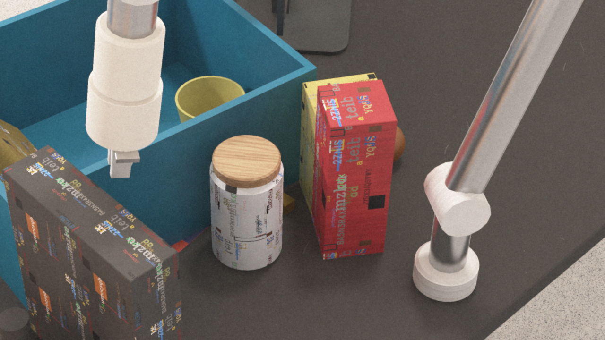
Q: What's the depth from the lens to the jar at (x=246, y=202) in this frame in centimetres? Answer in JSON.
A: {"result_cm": 134.8}
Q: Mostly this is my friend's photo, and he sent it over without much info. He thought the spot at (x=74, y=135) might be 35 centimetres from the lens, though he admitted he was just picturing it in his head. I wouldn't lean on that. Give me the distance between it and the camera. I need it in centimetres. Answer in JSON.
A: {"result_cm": 159.3}
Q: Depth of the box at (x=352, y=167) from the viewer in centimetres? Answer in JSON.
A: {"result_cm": 135.3}
